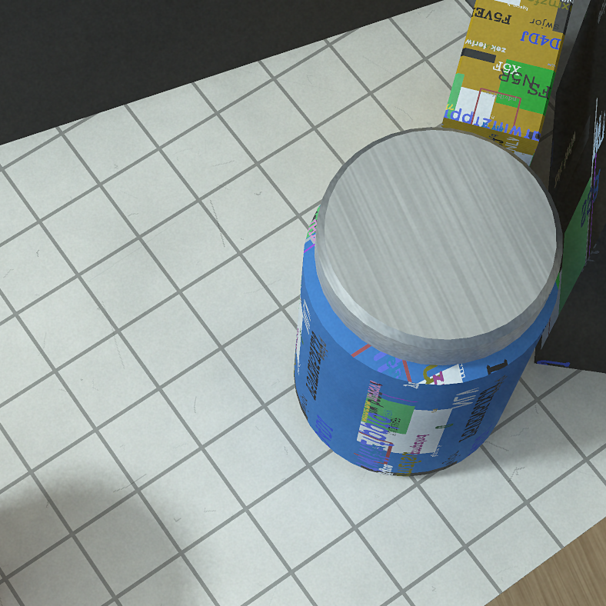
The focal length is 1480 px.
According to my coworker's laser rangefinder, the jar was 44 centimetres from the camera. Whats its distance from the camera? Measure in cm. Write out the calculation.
Distance from the camera ≈ 44.0 cm (given)
So the depth is 44.0 cm.
